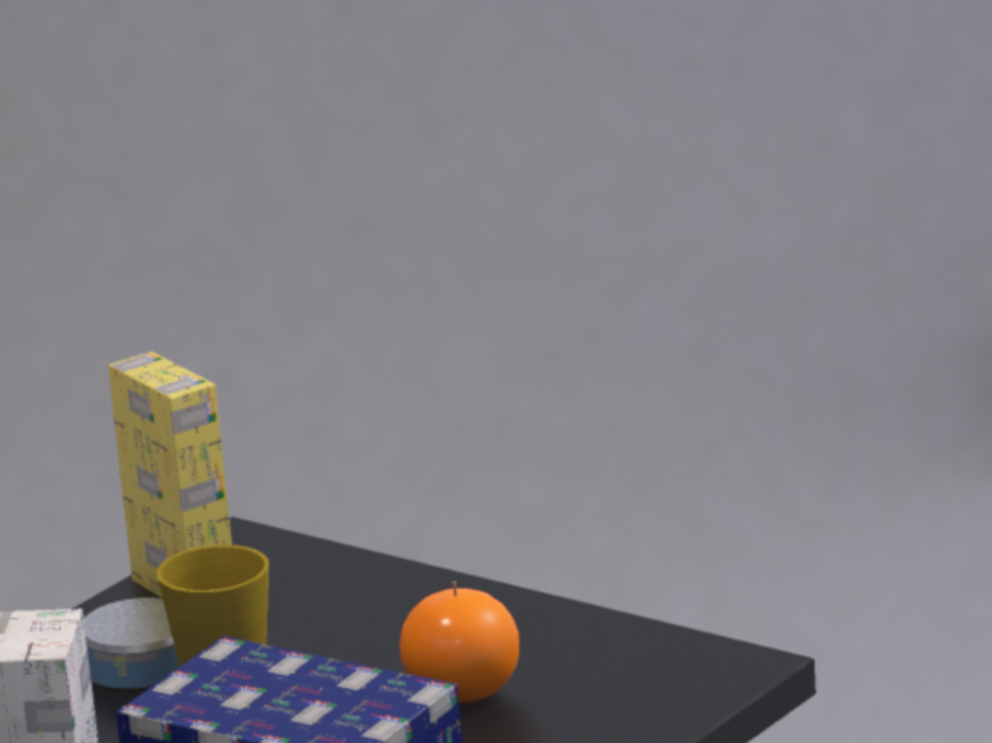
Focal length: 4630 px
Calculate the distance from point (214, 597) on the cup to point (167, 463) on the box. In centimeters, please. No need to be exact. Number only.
19
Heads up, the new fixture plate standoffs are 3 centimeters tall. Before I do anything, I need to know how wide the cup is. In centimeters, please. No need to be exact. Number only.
7
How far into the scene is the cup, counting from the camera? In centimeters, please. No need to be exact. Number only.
309
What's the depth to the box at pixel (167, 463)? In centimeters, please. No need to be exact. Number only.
325
